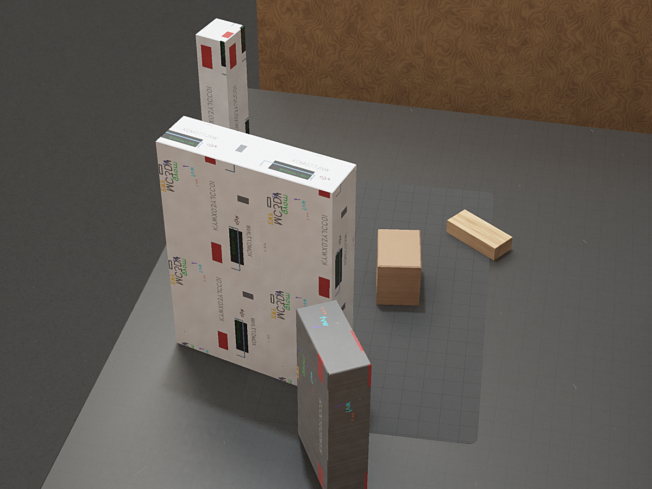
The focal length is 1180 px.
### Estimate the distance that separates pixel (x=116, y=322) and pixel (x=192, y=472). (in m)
Approx. 1.108 metres

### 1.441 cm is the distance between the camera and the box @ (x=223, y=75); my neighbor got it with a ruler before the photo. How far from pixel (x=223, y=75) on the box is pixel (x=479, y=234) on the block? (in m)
Approx. 0.366 metres

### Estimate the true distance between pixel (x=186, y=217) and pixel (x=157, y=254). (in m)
Approx. 1.232 metres

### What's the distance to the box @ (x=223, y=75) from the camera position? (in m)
Roughly 1.441 metres. The 1.441 cm figure must have the wrong number or unit.

